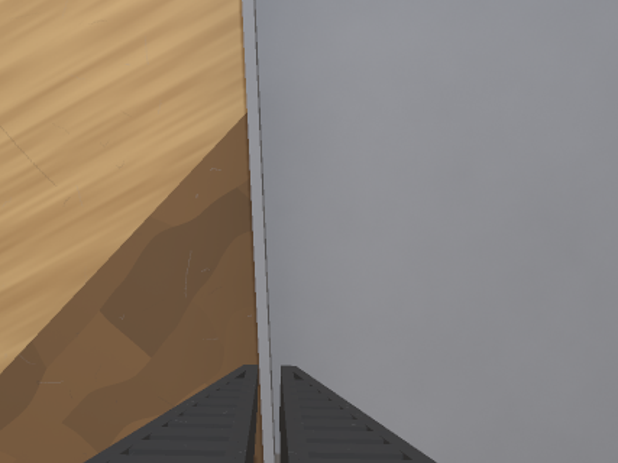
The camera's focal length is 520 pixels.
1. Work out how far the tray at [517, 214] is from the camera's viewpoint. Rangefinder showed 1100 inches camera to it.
That 1100 inches doesn't fit this picture. I'd estimate 8.6 inches.
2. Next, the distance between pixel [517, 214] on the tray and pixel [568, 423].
3.7 inches.
